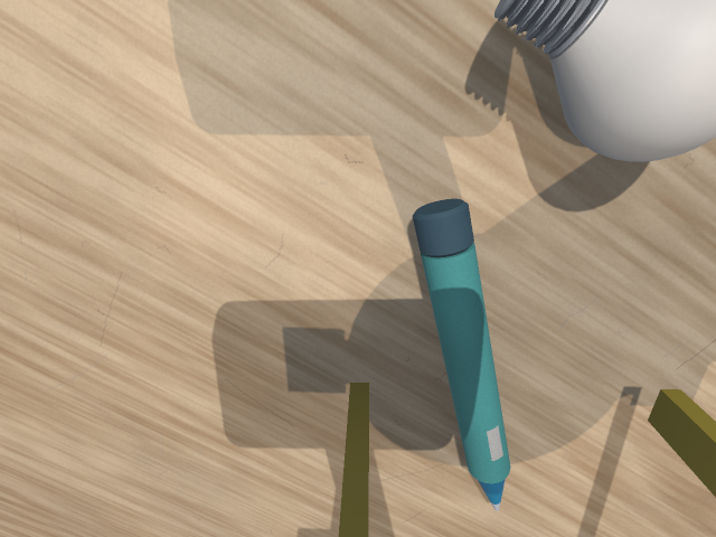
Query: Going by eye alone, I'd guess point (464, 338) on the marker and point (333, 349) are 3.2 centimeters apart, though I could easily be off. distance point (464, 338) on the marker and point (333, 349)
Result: I'd say 4.2 centimeters.
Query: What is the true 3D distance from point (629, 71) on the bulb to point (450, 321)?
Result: Straight line: 6.2 centimeters.
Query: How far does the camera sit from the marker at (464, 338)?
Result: That's 9.6 centimeters.
